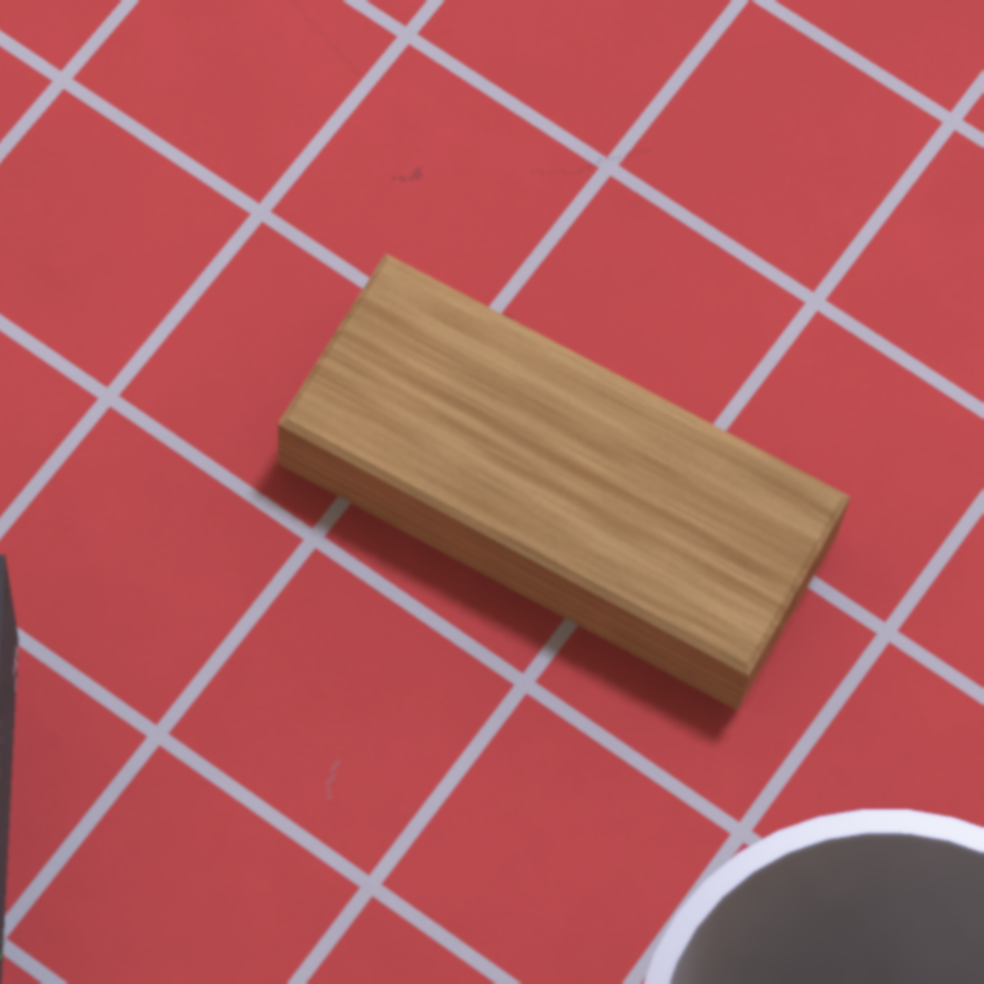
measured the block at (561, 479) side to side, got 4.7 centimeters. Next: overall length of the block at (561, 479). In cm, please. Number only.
10.5
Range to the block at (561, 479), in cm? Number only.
80.7
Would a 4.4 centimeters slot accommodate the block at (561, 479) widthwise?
No
